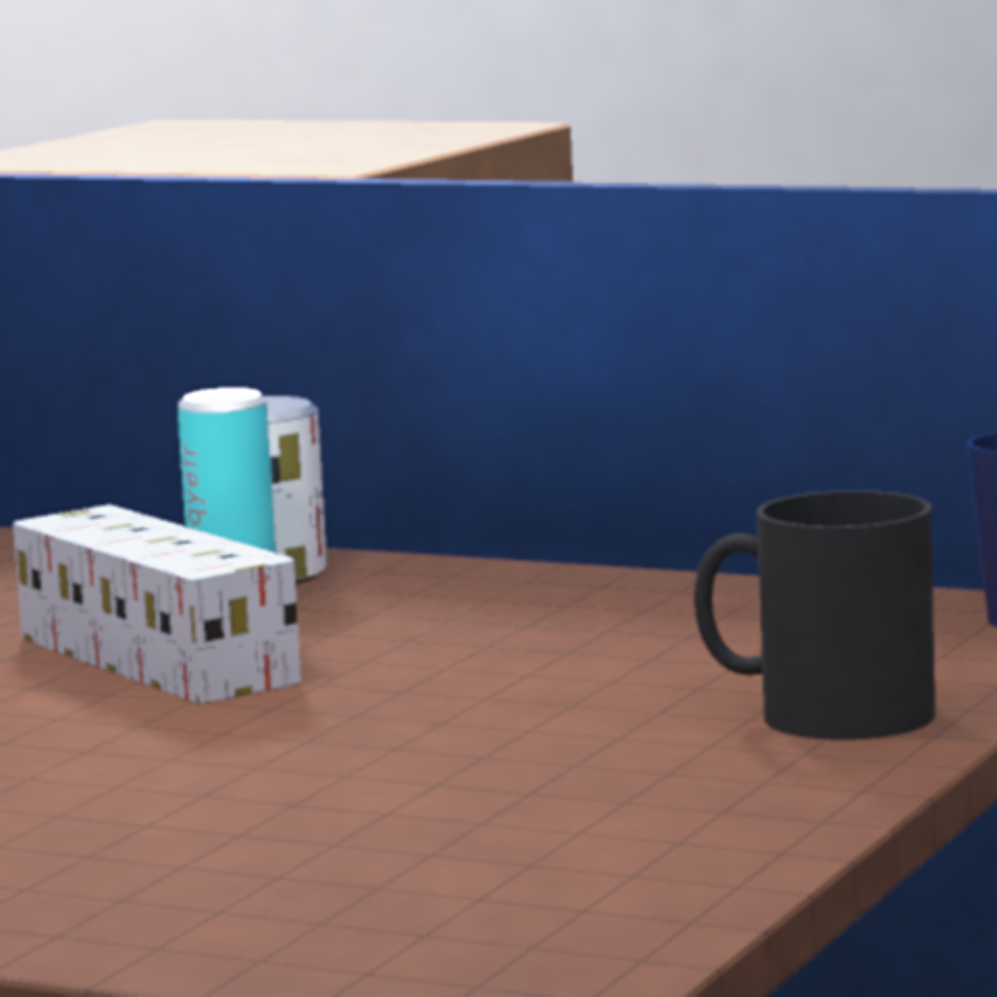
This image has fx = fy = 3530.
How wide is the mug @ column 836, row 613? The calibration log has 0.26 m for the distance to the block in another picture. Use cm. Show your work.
Depth ≈ 185.1 cm
Edge pixels: (697, 618), (933, 613)
Size in the image = sqrt((933 - 697)^2 + (618 - 613)^2) = 236 px
Physical size = depth * size in the image / focal length = 185.1 * 236 / 3530 = 12.4 cm
